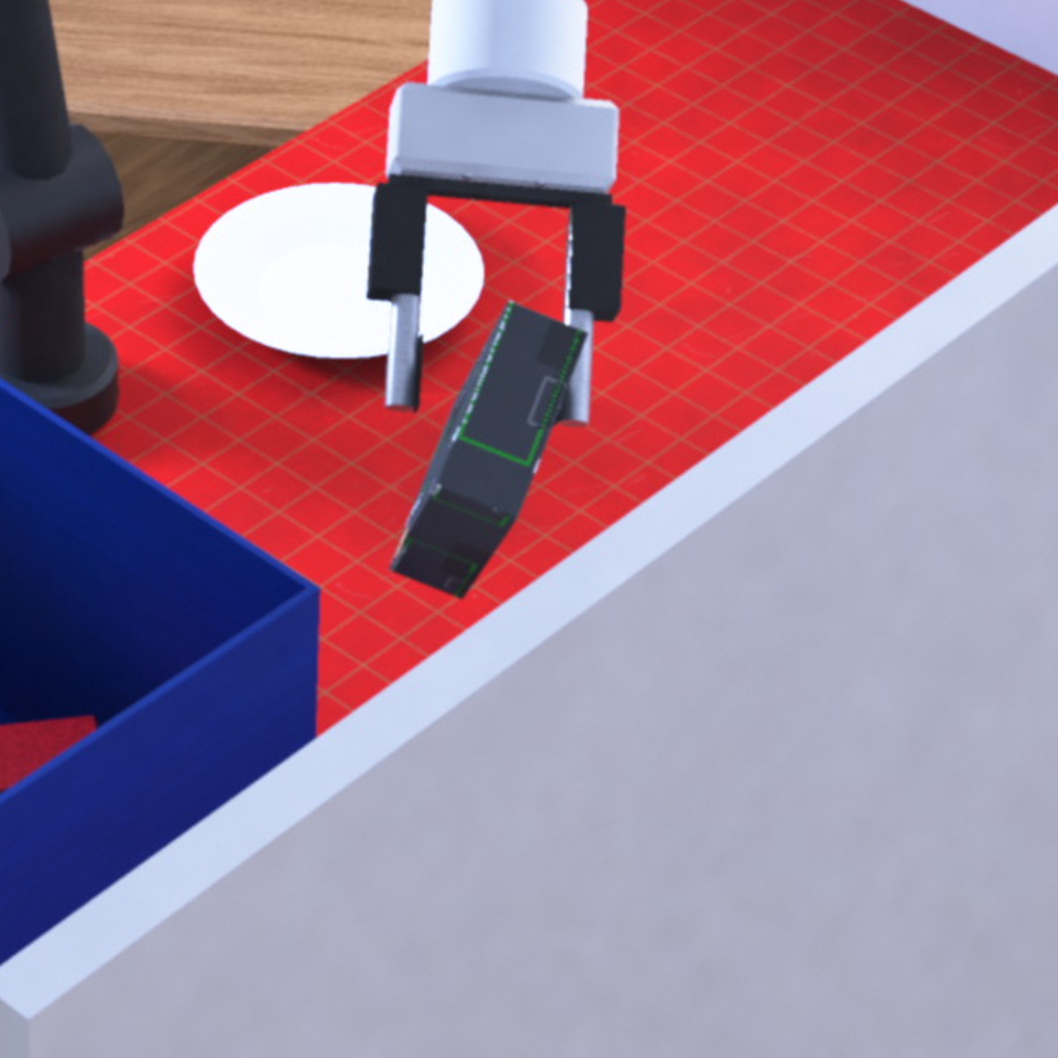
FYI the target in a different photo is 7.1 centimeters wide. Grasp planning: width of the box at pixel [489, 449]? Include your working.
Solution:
Depth ≈ 171.1 cm
Edges: (443, 433), (535, 469)
Apparent size = √((535 - 443)² + (469 - 433)²) = 99 px
Focal length ≈ 3930 px
Physical size = depth · apparent size / focal length = 171.1 · 99 / 3930 = 4.3 cm
